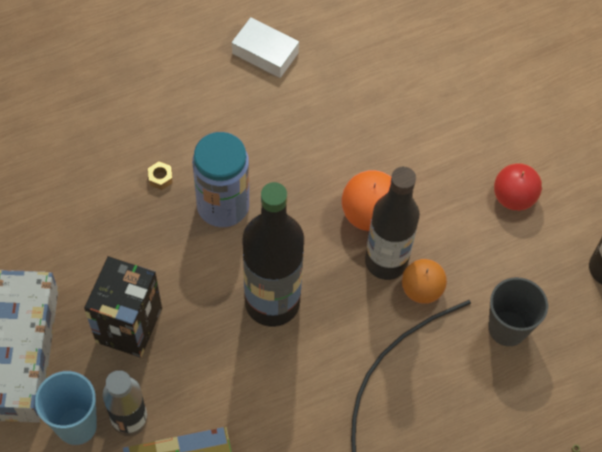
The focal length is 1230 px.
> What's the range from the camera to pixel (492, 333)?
about 5.4 ft
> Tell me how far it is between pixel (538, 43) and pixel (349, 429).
about 2.2 ft
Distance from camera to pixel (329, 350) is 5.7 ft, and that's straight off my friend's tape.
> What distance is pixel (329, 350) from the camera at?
5.7 ft
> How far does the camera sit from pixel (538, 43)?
about 6.5 ft
